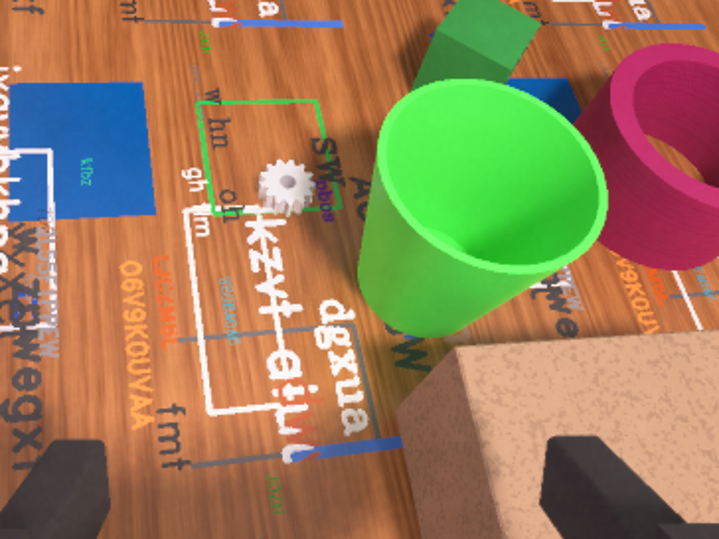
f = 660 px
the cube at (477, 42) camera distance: 32.8 centimeters
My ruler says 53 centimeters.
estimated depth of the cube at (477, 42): 53 centimeters
